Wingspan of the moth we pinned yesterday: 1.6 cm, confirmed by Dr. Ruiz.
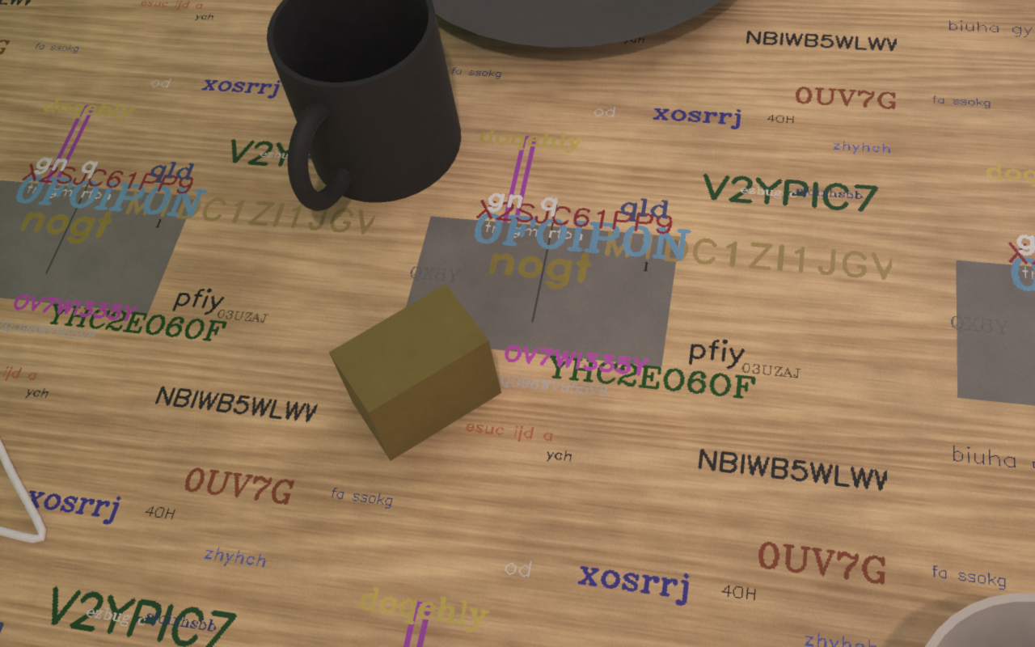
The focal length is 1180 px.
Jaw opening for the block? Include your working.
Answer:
Depth ≈ 52.3 cm
Edge pixels: (357, 408), (481, 331)
Size in pixels = √((481 - 357)² + (408 - 331)²) = 146 px
Physical size = depth · size in pixels / focal length = 52.3 · 146 / 1180 = 6.5 cm
